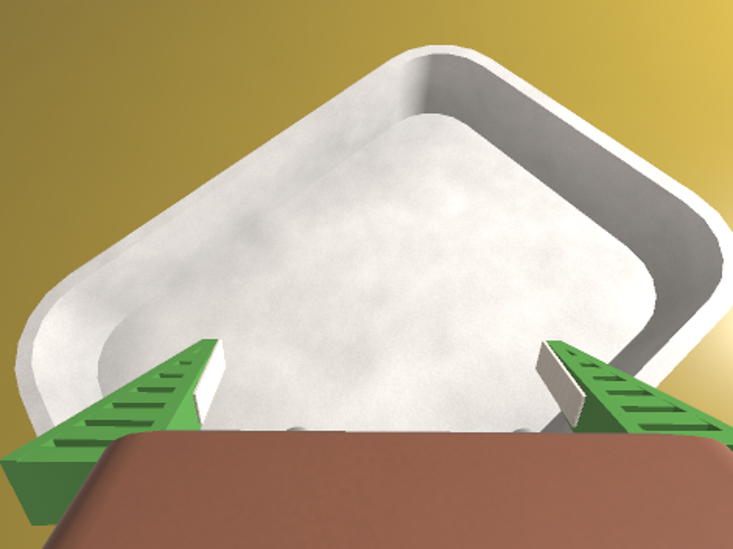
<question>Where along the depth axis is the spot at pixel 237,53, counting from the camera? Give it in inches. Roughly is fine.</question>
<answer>10 inches</answer>
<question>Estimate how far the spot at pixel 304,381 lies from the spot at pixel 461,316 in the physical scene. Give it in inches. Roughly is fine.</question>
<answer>3 inches</answer>
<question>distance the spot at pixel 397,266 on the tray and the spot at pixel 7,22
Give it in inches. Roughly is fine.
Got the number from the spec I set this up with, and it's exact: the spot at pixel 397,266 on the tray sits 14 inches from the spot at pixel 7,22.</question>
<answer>14 inches</answer>
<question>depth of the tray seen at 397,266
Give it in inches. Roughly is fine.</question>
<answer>8 inches</answer>
